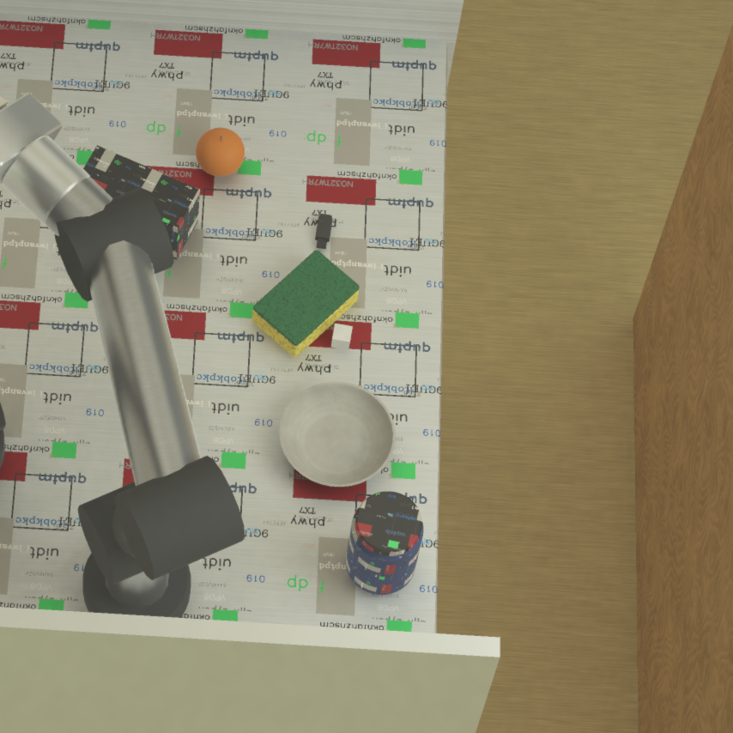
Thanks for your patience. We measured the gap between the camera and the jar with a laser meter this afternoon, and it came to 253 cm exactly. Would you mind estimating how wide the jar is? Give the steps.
Depth ≈ 253.0 cm (as stated)
Edges: (350, 536), (419, 549)
Size in pixels = sqrt((419 - 350)^2 + (549 - 536)^2) = 70 px
Focal length ≈ 2970 px
Real size = depth * size in pixels / focal length = 253.0 * 70 / 2970 = 6.0 cm
